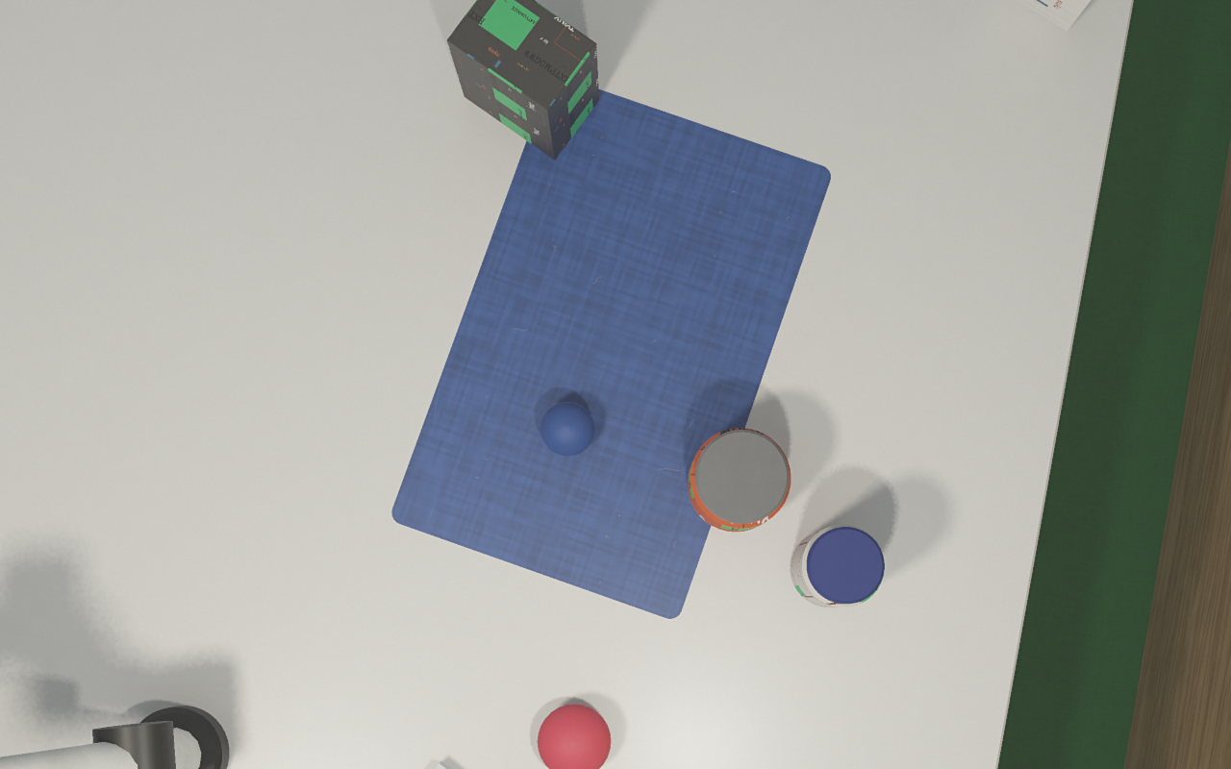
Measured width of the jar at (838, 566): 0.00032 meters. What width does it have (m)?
I think there's been a mix-up: it looks like 0.06 meters, not 0.00032 meters.
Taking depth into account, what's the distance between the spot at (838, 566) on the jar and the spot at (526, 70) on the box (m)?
0.42 meters.
